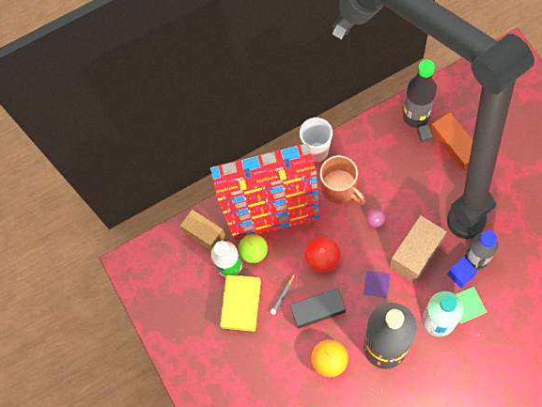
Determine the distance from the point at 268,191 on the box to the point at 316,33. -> approximately 69 cm
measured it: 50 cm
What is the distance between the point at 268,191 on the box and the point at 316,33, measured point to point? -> 50 cm
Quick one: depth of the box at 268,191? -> approximately 115 cm
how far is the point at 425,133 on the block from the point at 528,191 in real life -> approximately 18 cm
